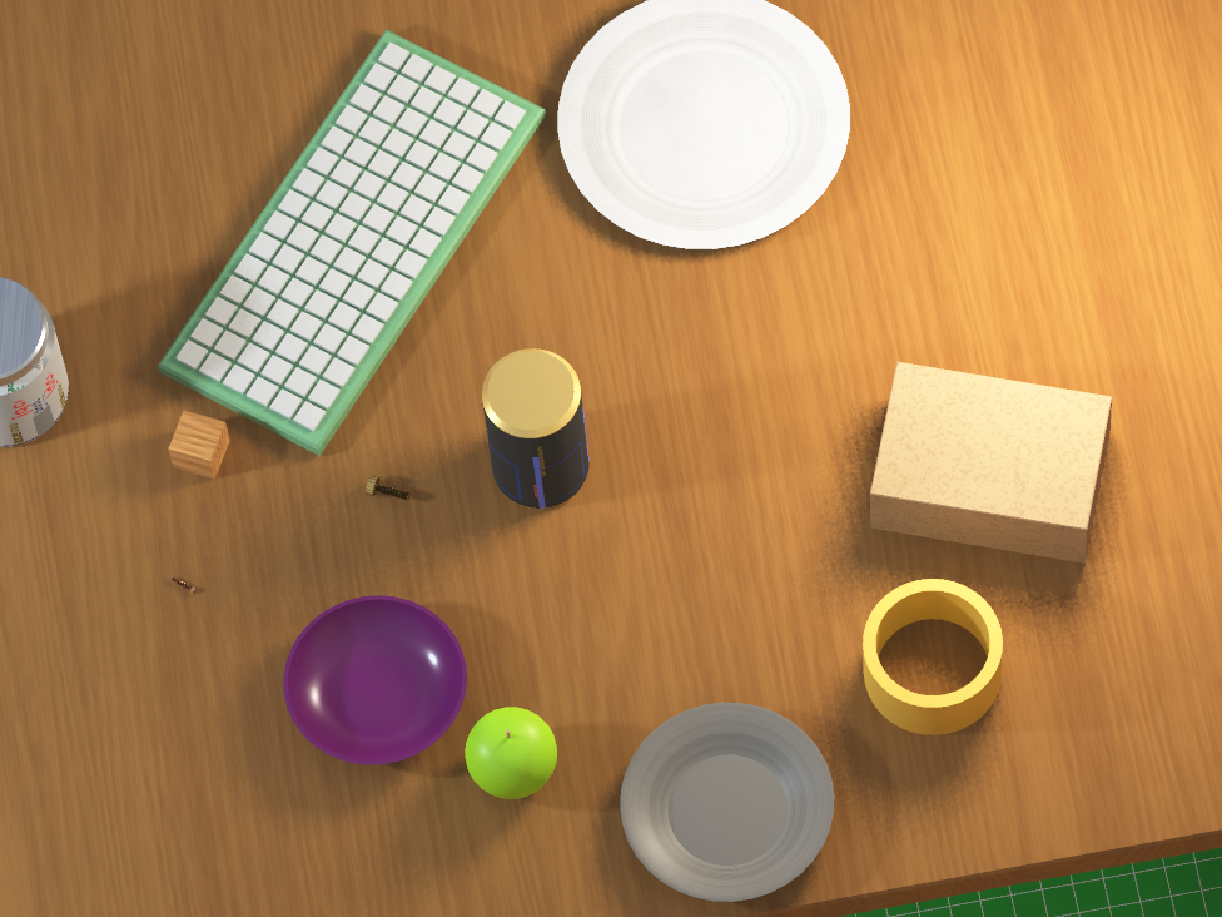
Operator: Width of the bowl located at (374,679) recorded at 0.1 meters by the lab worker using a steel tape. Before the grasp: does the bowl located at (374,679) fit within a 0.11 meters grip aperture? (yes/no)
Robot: yes
